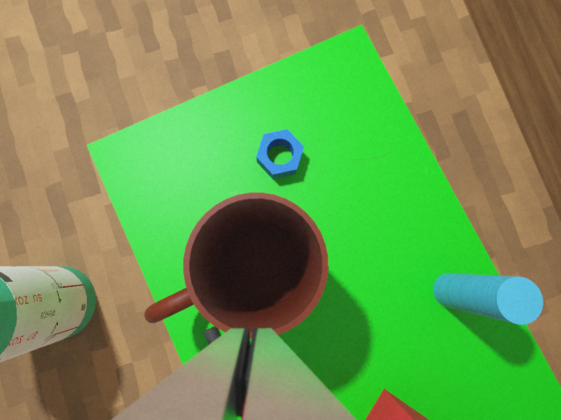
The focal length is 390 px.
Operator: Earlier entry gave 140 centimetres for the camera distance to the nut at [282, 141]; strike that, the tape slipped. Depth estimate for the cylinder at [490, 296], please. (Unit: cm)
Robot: Estimated at 22.2cm.
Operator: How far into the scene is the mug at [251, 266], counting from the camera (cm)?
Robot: About 29.3cm from the camera.
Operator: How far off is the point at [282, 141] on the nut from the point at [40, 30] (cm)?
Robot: About 22.1cm, straight-line.
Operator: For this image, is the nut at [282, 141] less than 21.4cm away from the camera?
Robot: No
